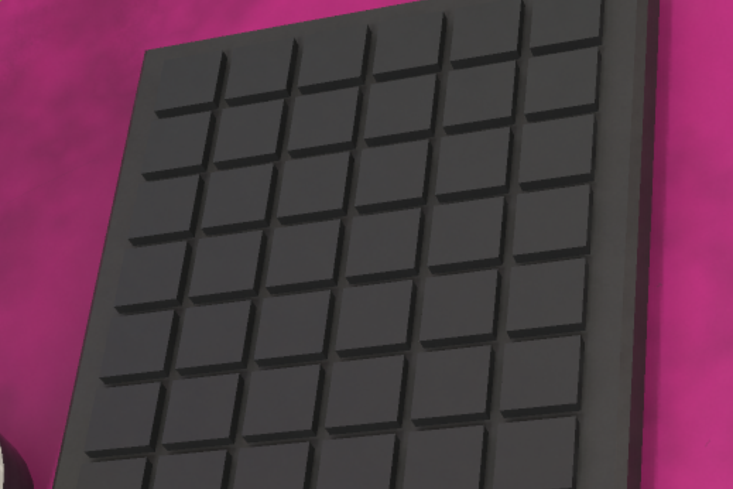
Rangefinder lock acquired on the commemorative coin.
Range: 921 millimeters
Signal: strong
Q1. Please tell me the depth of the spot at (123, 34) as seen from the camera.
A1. 530 millimeters

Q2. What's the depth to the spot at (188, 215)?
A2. 459 millimeters

